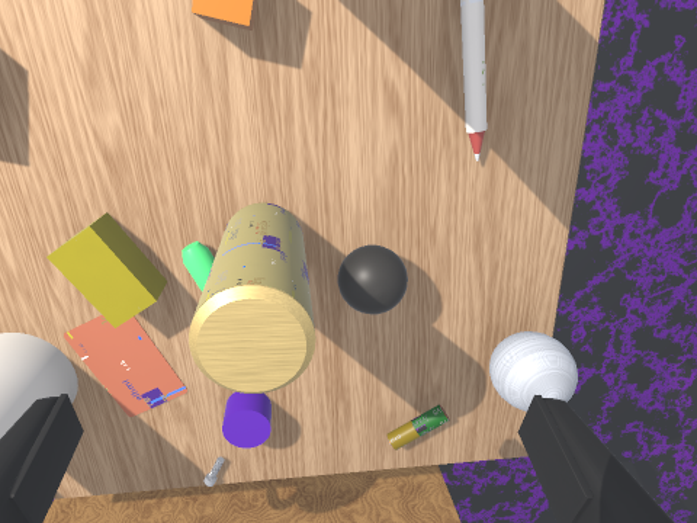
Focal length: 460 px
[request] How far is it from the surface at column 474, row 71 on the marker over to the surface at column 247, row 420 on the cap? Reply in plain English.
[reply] In the real scene, the surface at column 474, row 71 on the marker and the surface at column 247, row 420 on the cap are separated by 0.277 m, point to point.
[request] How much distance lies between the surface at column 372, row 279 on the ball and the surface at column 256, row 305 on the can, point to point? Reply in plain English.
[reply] The direct distance between the surface at column 372, row 279 on the ball and the surface at column 256, row 305 on the can works out to 0.116 m.
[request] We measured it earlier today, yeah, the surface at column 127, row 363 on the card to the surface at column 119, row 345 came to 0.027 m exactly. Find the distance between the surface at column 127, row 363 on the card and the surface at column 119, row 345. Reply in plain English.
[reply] The Euclidean distance from the surface at column 127, row 363 on the card to the surface at column 119, row 345 measures 0.027 m.
